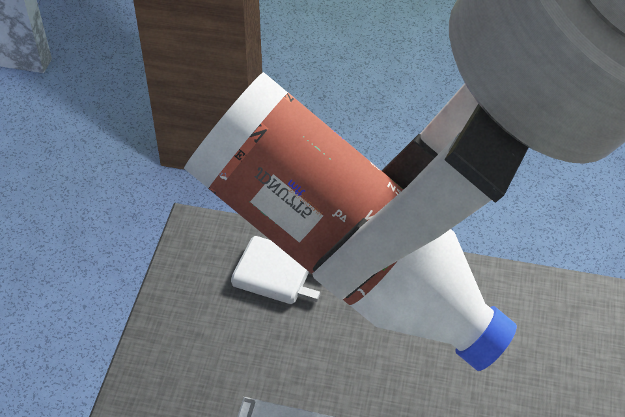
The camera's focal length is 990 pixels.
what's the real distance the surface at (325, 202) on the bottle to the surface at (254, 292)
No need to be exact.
10in

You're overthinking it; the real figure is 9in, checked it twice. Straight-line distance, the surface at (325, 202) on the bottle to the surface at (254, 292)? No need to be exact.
9in

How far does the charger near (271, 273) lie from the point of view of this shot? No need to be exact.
24in

